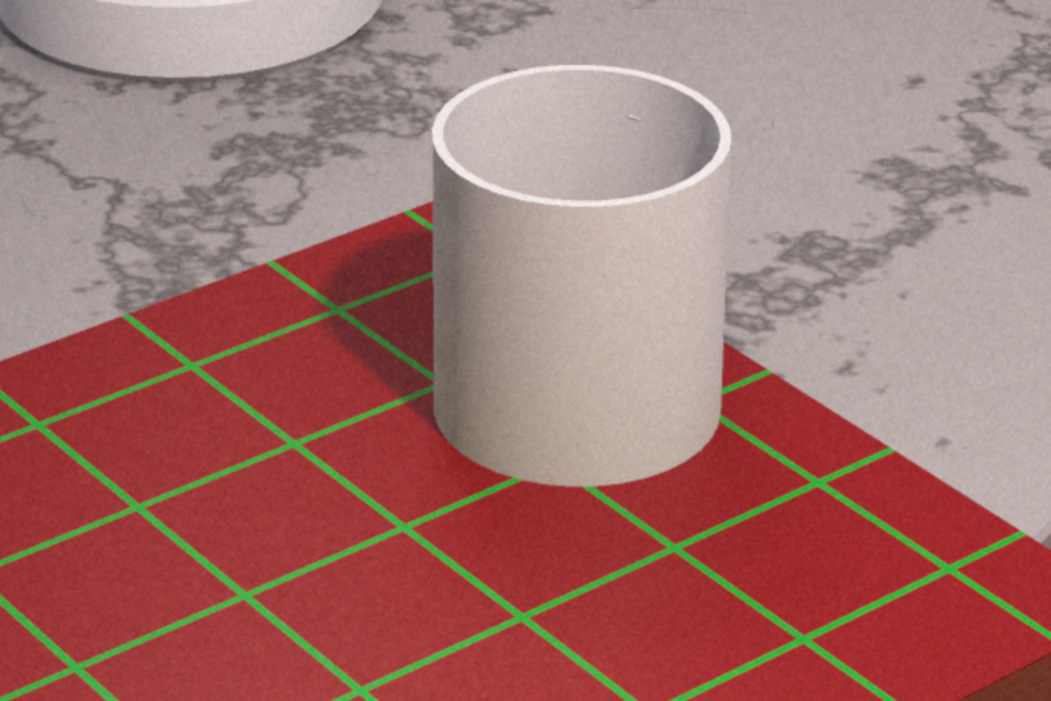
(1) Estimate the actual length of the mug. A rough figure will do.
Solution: 12 cm
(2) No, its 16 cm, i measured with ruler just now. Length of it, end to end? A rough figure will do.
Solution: 16 cm
